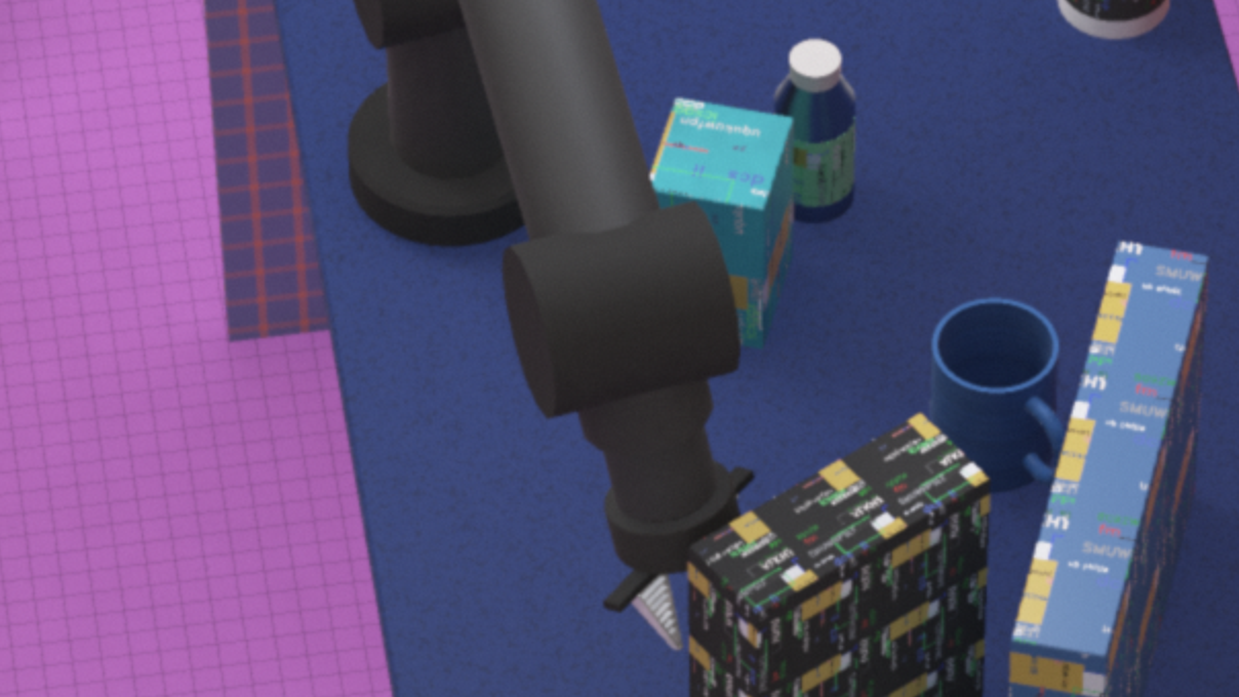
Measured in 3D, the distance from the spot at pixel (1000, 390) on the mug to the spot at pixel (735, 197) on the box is 0.19m.
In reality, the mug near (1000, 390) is 0.07m wide.
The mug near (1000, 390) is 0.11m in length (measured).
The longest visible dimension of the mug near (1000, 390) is 0.11m.
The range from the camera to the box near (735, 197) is 4.47m.
